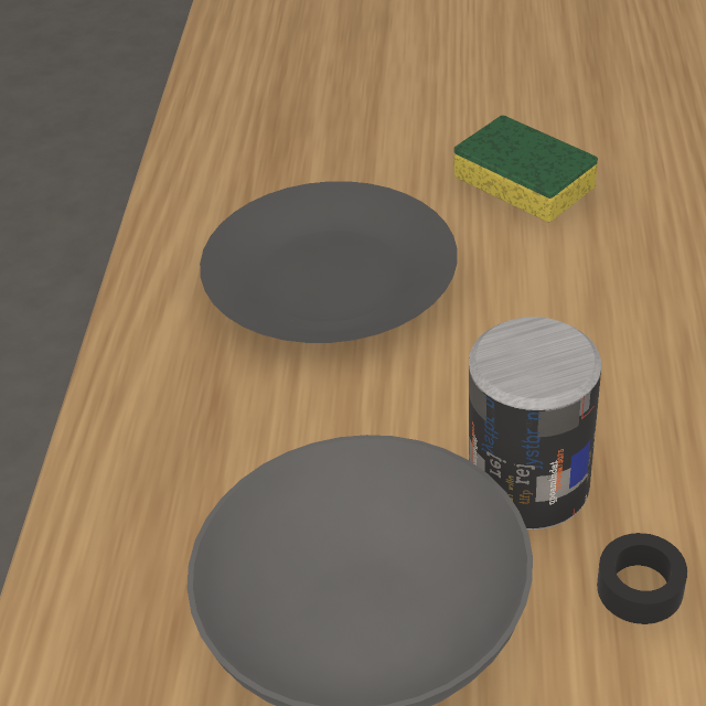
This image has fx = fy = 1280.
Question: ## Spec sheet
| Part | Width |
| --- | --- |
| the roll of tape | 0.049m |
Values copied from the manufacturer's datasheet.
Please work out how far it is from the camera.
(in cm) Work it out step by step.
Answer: Actual span = 4.9 cm (as stated)
Opposite edges: (597, 570), (684, 586)
Apparent span = √((684 − 597)² + (586 − 570)²) = 88 px
Distance from the camera = focal length × actual span / apparent span = 1280 × 4.9 / 88 = 71.3 cm
